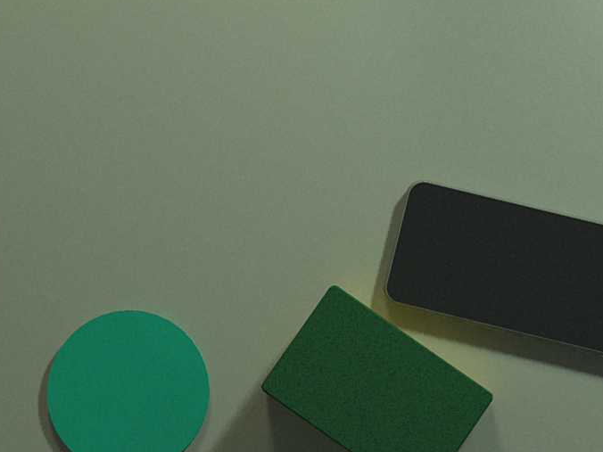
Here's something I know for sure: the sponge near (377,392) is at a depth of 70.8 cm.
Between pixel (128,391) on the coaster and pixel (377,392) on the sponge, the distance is 10.2 cm.
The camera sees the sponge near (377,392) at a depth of 70.8 cm.
